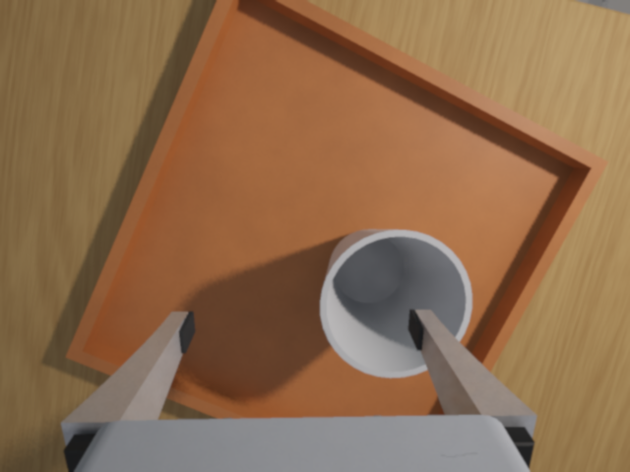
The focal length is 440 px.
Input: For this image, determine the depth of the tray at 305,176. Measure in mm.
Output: Measured from the camera, the tray at 305,176 is 271 millimetres away.
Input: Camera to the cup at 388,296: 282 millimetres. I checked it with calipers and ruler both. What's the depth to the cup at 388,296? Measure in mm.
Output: Relative to the camera, the cup at 388,296 sits at a depth of 282 millimetres.
